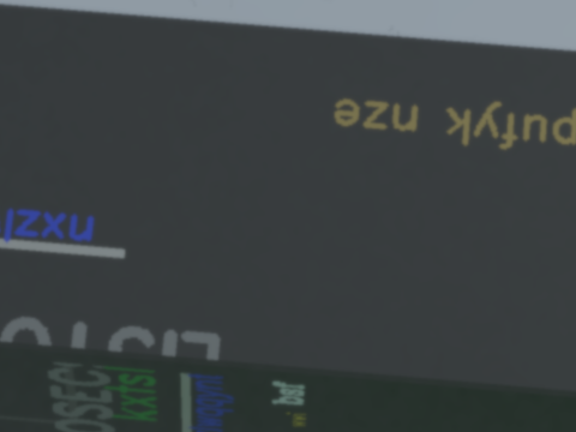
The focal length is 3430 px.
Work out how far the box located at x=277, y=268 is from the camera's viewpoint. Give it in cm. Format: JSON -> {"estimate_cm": 56.9}
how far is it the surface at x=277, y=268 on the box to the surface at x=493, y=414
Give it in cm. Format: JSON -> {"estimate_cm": 4.4}
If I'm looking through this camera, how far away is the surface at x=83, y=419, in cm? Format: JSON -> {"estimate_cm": 59.3}
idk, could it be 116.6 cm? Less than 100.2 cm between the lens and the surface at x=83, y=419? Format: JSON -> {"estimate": true}
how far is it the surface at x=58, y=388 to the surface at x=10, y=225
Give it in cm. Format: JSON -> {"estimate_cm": 3}
